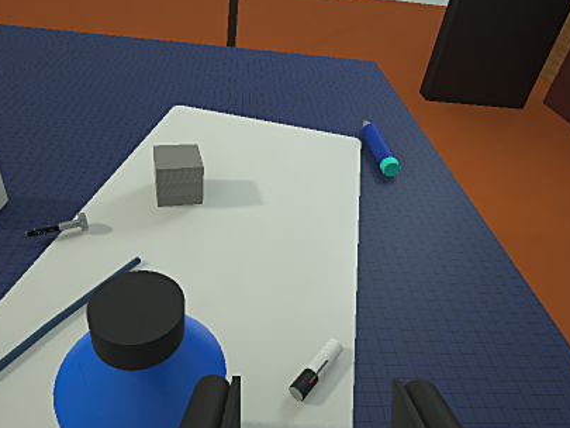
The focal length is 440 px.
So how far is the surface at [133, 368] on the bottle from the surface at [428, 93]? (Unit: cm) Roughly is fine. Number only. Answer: 250
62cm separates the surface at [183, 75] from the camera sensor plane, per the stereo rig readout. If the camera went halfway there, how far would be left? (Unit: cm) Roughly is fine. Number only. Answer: 31
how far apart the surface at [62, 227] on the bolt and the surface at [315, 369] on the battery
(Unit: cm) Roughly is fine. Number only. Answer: 22
